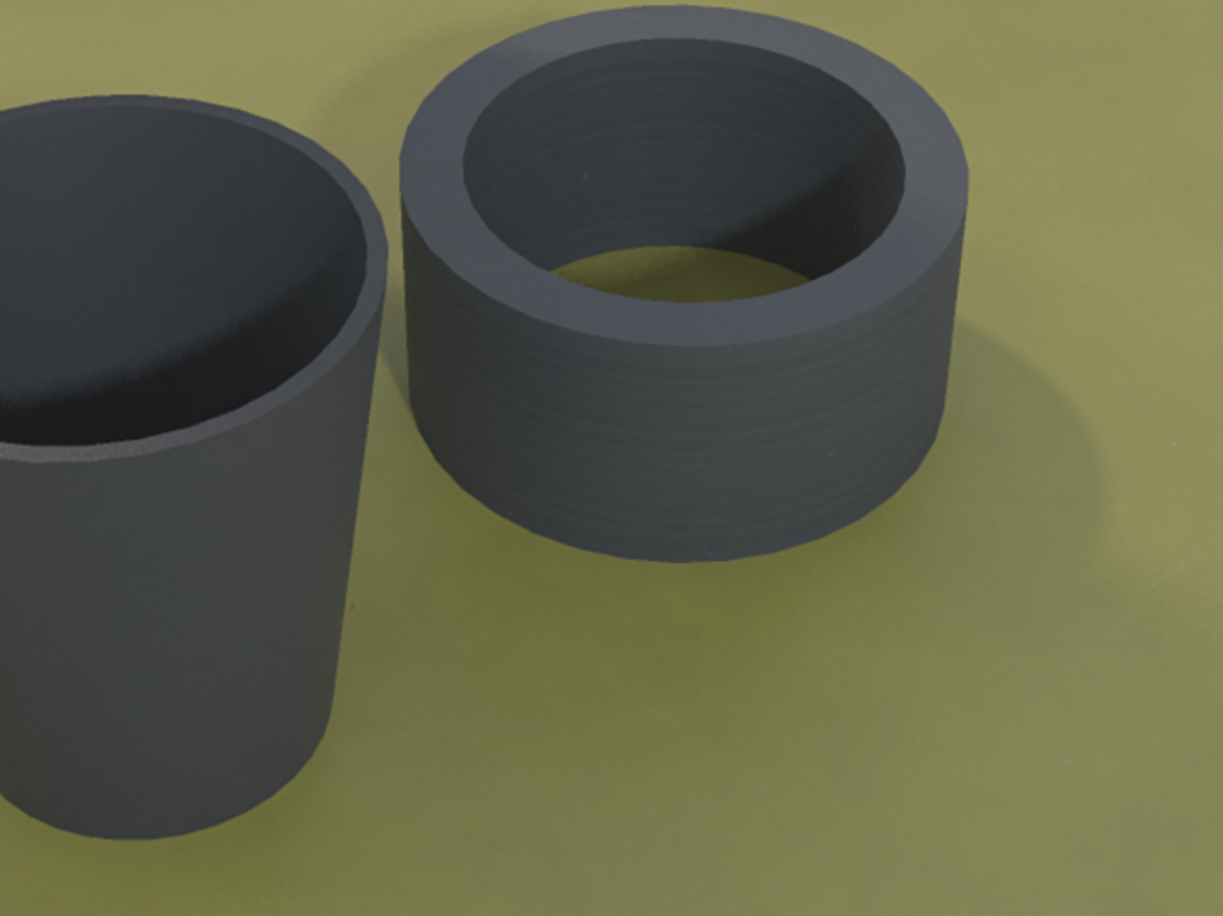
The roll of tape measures 9.4 cm across.
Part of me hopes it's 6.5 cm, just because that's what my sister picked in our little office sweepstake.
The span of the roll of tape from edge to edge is 9.4 cm.
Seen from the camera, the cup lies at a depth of 39.3 cm.
